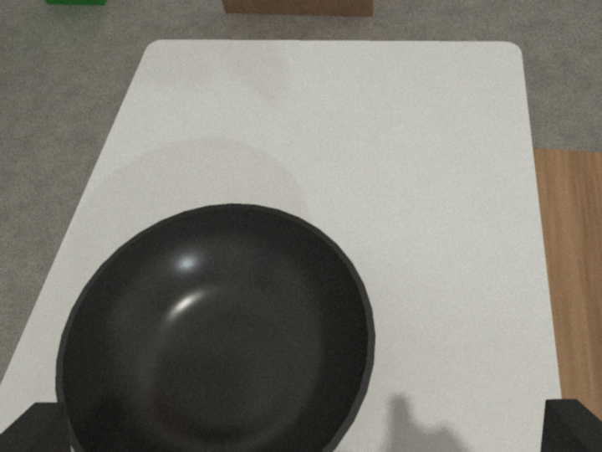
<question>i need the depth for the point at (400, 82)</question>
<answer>0.35 m</answer>
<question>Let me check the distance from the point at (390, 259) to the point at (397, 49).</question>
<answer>0.164 m</answer>
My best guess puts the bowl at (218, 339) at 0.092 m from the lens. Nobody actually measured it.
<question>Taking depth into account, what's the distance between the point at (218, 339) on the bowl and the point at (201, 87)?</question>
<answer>0.185 m</answer>
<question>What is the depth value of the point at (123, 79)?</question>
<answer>1.743 m</answer>
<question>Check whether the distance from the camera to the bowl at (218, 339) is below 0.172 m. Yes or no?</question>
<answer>No</answer>
